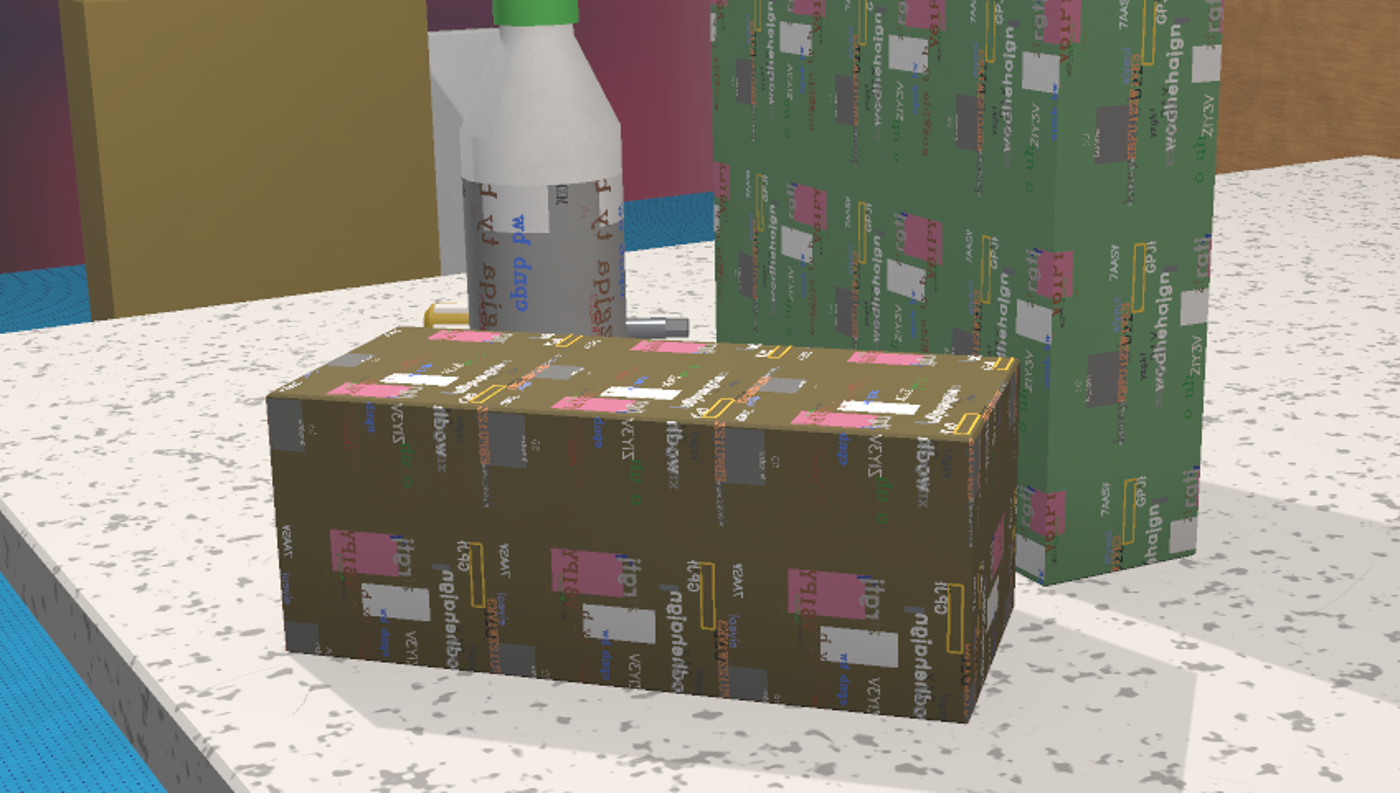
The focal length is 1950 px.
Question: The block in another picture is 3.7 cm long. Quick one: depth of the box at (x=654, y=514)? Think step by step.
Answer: Real span ≈ 19.7 cm
Endpoints: (274, 503), (1014, 542)
Span in pixels = √((1014 - 274)² + (542 - 503)²) = 741 px
Depth = focal length × real span / span in pixels = 1950 × 19.7 / 741 = 51.8 cm
